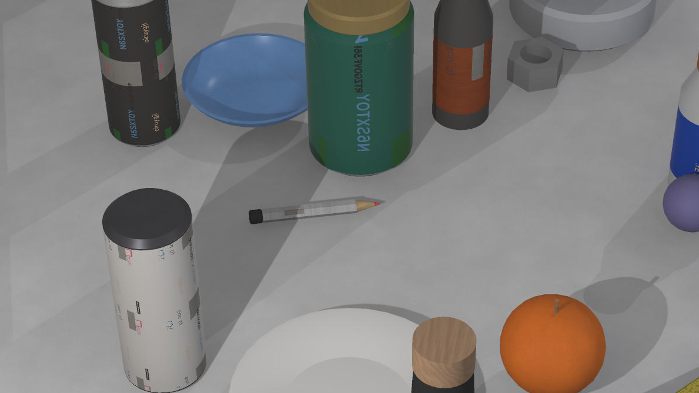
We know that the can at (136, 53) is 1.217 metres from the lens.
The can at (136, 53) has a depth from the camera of 1.217 metres.
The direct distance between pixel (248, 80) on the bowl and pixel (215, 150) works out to 0.08 metres.
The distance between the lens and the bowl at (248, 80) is 1.33 metres.
